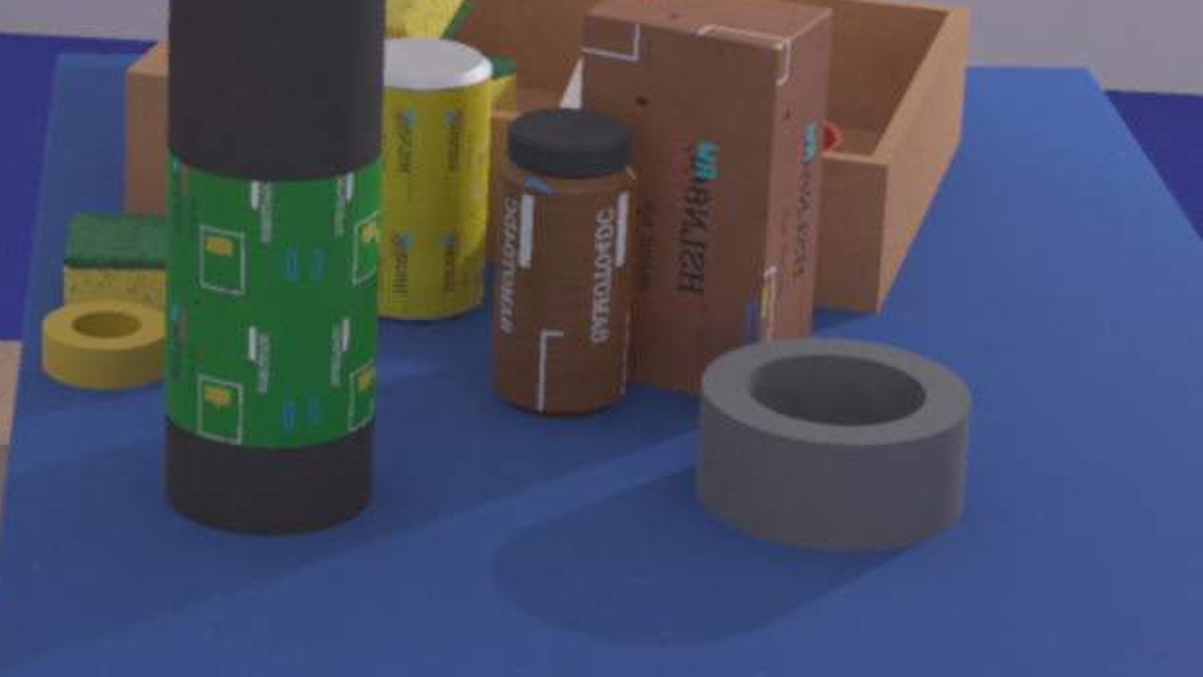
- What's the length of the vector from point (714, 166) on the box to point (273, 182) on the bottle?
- 0.25 metres.
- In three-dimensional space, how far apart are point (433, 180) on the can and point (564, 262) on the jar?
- 0.12 metres.
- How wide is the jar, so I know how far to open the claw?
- 0.06 metres.
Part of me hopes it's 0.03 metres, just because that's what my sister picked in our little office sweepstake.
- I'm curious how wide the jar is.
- 0.06 metres.
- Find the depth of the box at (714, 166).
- 1.72 metres.
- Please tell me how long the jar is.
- 0.14 metres.
